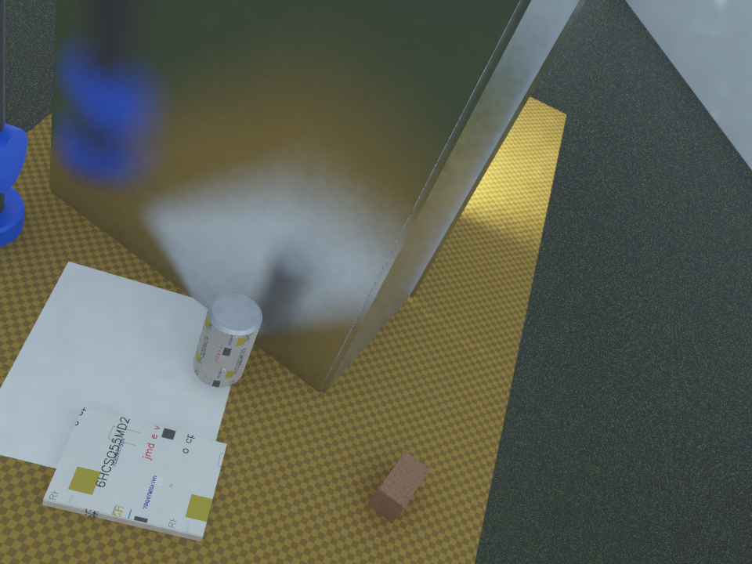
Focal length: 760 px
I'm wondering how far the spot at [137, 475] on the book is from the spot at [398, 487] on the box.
about 0.31 m
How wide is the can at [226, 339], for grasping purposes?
about 0.06 m
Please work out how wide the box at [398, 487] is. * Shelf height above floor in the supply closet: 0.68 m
about 0.04 m
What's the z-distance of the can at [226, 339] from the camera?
about 0.9 m
